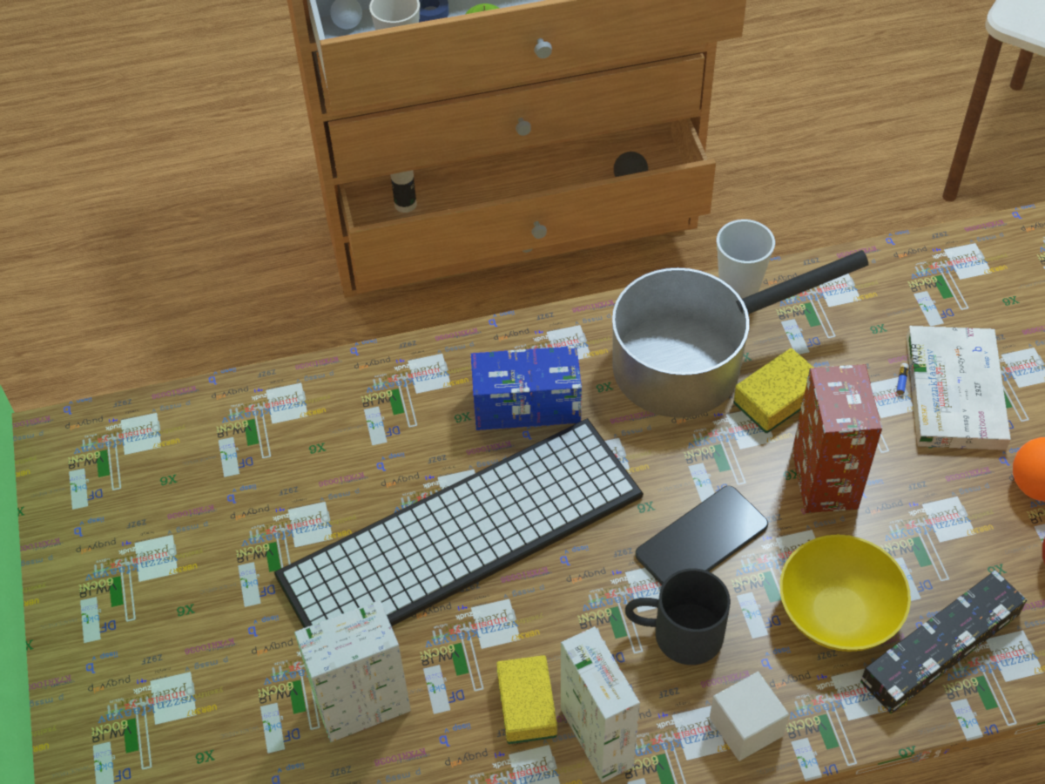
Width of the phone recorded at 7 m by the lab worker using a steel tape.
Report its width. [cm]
I think there's been a mix-up: it looks like 7 centimeters, not 7 m.
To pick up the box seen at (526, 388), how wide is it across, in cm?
About 13 centimeters.
